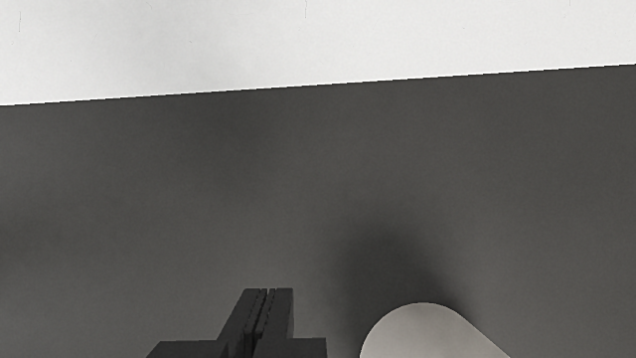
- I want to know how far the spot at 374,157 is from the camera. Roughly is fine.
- 21 cm
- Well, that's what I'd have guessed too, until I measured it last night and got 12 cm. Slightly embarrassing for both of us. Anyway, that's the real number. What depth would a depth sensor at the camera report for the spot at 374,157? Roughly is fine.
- 12 cm
